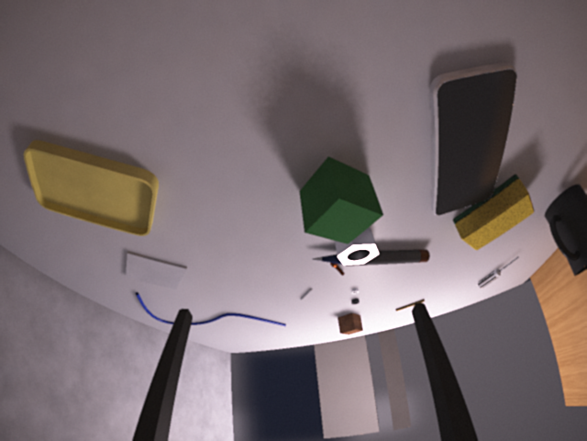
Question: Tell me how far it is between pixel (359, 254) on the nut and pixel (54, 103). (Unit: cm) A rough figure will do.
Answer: 30cm.

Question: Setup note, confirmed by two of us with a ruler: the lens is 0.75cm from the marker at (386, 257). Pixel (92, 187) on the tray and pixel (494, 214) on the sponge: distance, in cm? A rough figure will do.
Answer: 37cm.

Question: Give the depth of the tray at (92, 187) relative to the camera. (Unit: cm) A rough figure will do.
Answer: 18cm.

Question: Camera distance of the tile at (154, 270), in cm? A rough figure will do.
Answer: 29cm.

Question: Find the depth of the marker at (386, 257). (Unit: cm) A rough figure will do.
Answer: Roughly 29cm. The 0.75cm figure must have the wrong number or unit.

